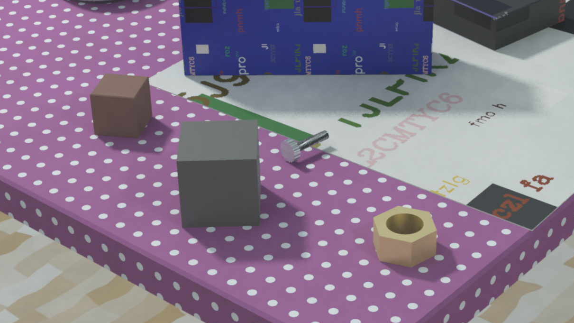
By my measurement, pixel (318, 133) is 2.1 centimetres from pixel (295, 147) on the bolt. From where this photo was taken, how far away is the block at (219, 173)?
about 61.8 centimetres
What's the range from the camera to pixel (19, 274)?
about 176.6 centimetres
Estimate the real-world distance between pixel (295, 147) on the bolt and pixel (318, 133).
2.1 centimetres
